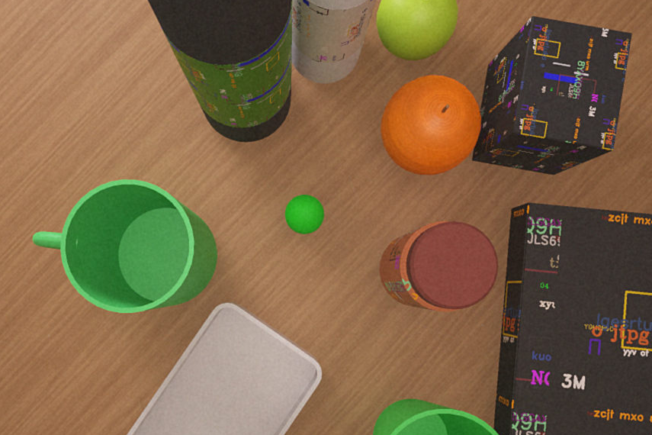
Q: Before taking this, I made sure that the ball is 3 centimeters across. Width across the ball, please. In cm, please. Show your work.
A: Real size = 3.0 cm (from the question)
So the width is 3.0 cm.
